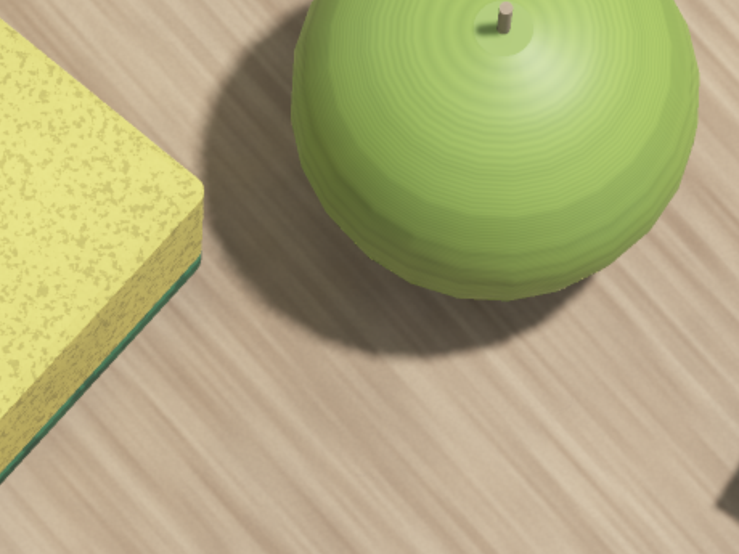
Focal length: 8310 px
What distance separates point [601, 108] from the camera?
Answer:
Approx. 150 centimeters.
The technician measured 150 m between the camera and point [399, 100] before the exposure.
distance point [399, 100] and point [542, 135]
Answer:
Approx. 3 centimeters.
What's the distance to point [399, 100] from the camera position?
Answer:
I think there's been a mix-up: it looks like 150 centimeters, not 150 m.
